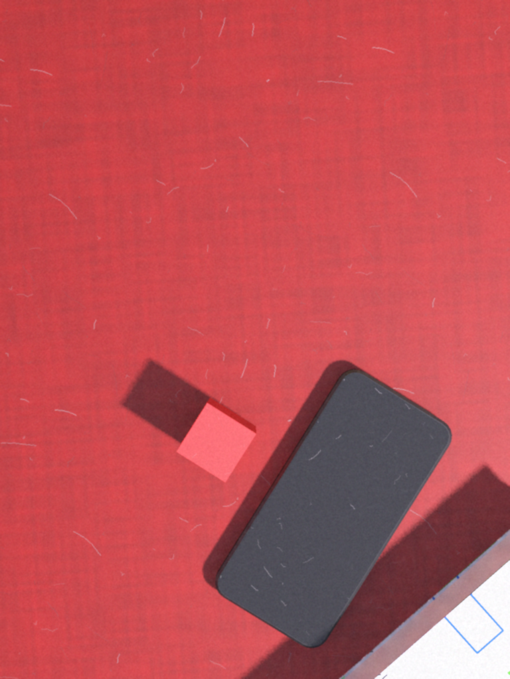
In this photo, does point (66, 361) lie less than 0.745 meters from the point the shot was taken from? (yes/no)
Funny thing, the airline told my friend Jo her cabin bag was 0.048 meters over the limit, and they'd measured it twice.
Yes
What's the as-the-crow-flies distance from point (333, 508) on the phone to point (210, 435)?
approx 0.079 meters
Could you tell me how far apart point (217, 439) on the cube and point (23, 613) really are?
It's about 0.148 meters.
